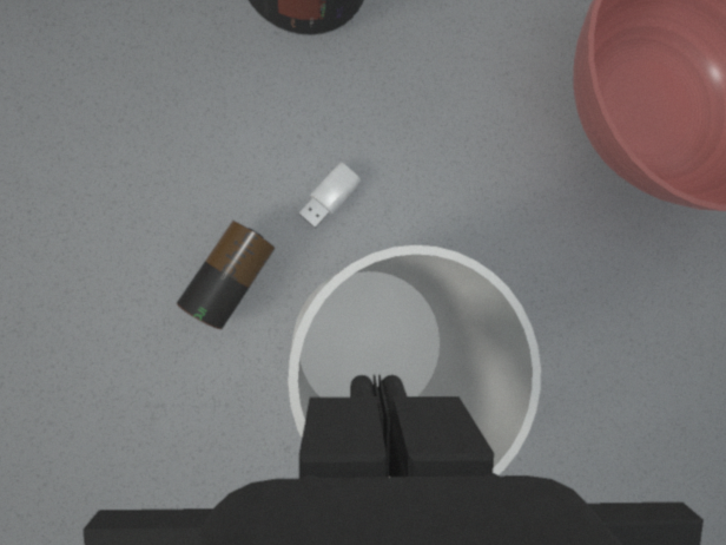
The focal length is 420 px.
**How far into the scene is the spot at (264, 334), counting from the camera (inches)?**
9 inches, roughly.

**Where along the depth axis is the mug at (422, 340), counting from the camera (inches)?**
I'd estimate 9 inches.

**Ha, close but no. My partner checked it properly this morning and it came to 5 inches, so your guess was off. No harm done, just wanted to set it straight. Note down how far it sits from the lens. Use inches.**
Using the given value, 5 inches.

